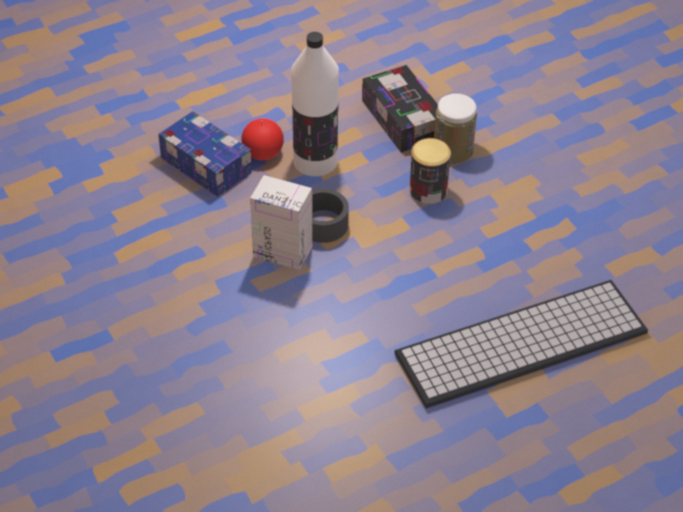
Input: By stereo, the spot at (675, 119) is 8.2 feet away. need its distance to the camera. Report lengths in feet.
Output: 8.2 feet.
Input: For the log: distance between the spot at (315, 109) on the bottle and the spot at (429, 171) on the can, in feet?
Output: Approximately 0.7 feet.
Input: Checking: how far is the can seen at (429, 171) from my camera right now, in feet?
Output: Approximately 7.5 feet.
